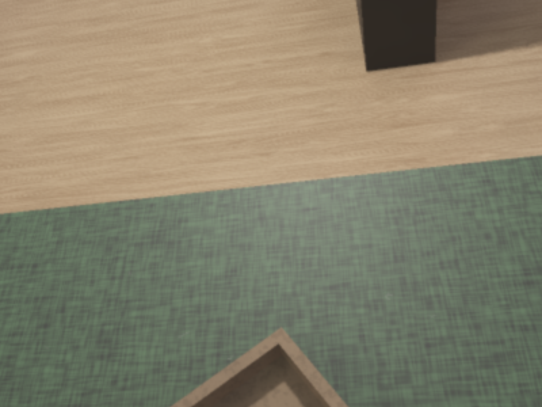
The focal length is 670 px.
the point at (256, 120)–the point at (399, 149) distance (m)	0.33
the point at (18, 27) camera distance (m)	1.93
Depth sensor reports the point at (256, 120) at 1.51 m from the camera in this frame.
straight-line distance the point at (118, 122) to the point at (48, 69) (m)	0.35
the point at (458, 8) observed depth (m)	1.64
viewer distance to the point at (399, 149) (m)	1.38
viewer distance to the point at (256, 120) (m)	1.51
